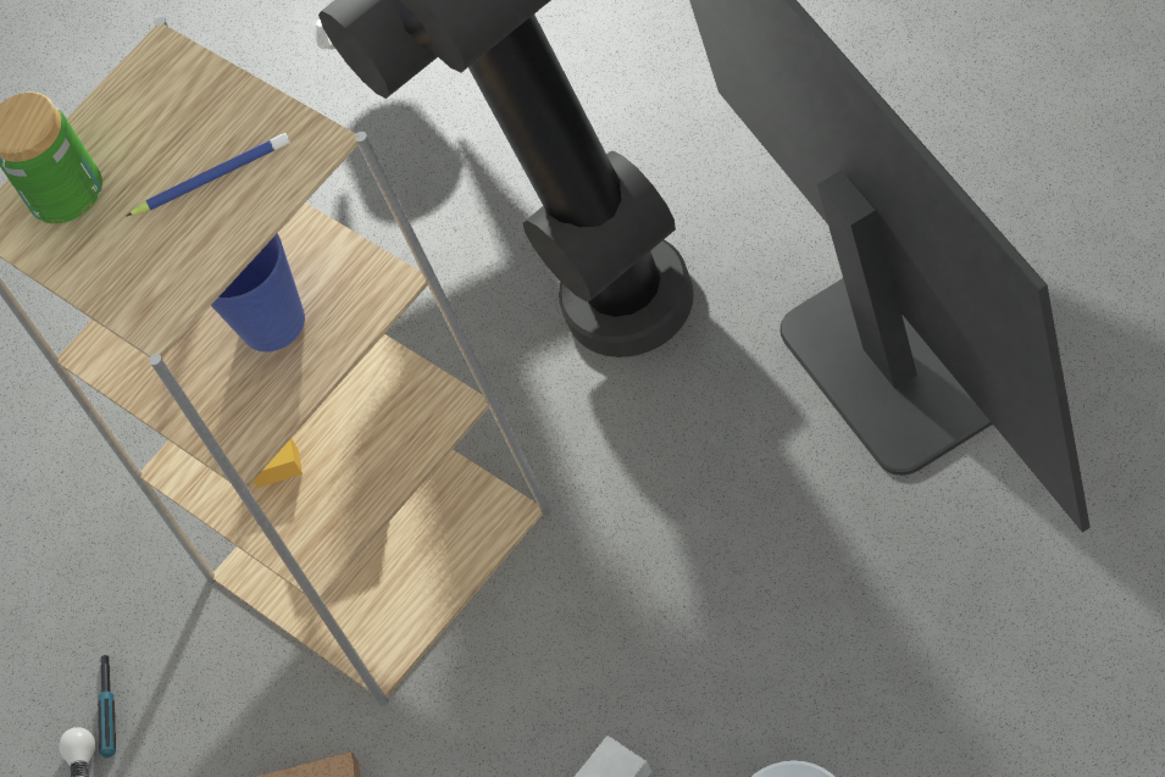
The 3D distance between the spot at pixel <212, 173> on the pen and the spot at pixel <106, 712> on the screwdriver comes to 2.2 ft.
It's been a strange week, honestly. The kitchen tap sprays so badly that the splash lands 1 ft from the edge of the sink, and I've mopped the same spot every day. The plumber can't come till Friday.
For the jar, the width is 0.2 ft.
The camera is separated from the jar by 7.1 ft.
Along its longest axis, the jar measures 0.4 ft.
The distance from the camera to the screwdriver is 8.7 ft.
